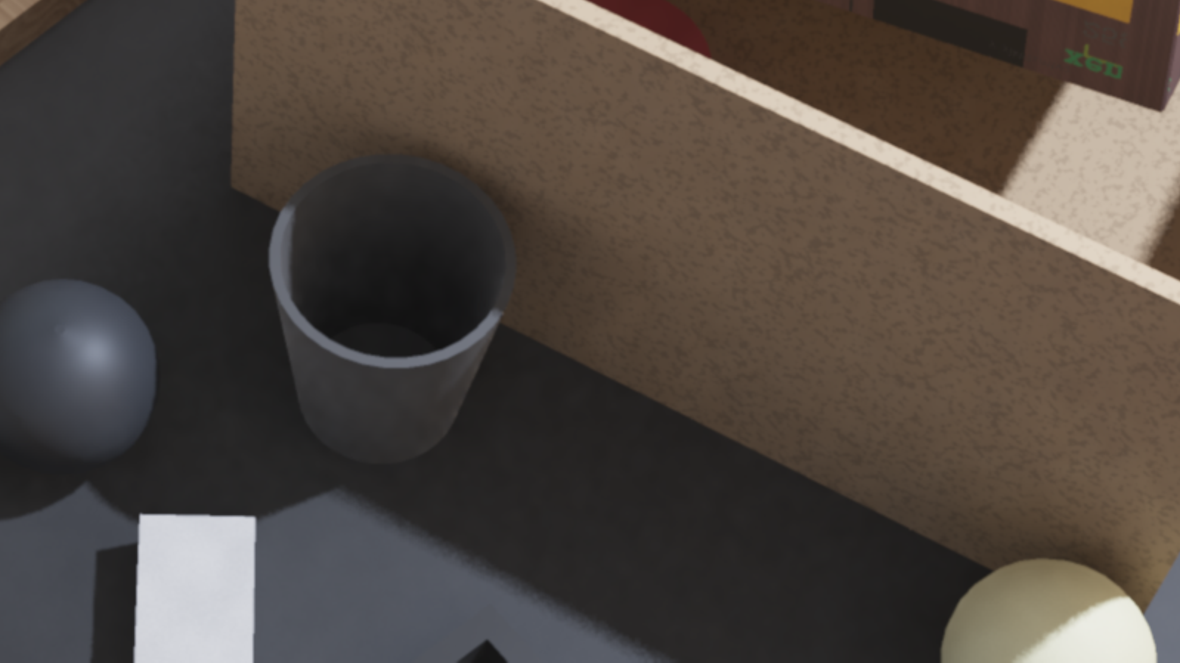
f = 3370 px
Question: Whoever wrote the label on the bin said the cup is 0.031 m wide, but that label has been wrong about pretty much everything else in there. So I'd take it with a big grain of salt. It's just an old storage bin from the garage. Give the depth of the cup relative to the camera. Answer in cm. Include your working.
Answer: True size: about 6.7 cm
Edges: (271, 254), (484, 352)
Size in pixels = sqrt((484 - 271)^2 + (352 - 254)^2) = 234 px
Distance = focal length * true size / size in pixels = 3370 * 6.7 / 234 = 96.5 cm
